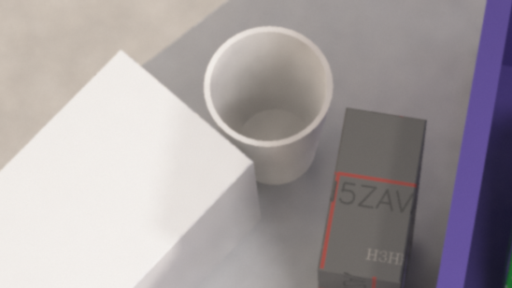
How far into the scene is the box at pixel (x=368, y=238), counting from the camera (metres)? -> Somewhere near 0.859 m.
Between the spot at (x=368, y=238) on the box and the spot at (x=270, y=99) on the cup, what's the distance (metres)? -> roughly 0.229 m
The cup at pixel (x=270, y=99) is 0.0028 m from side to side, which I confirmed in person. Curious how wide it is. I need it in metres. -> It looks closer to 0.068 m, so I'd double-check that 0.0028 m.
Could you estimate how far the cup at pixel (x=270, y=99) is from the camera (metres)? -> I'd estimate 1.067 m.
